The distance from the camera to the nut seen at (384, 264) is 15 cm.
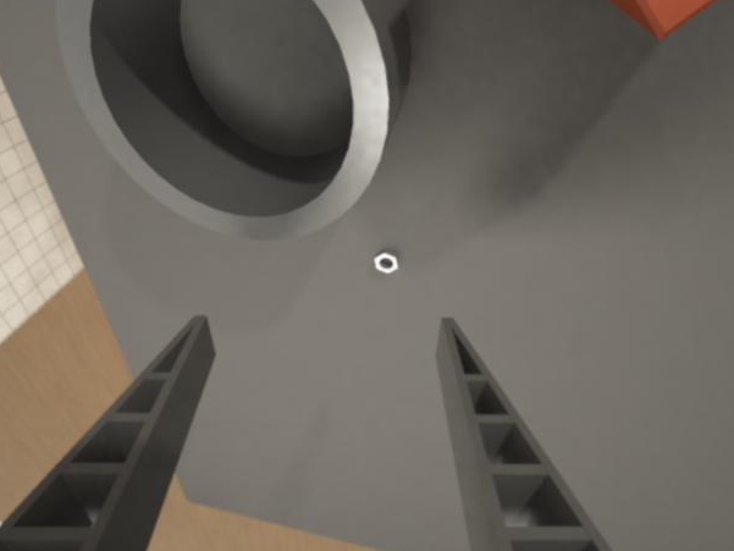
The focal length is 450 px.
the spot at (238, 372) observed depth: 21 cm
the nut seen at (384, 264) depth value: 15 cm
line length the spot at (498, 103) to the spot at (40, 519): 12 cm
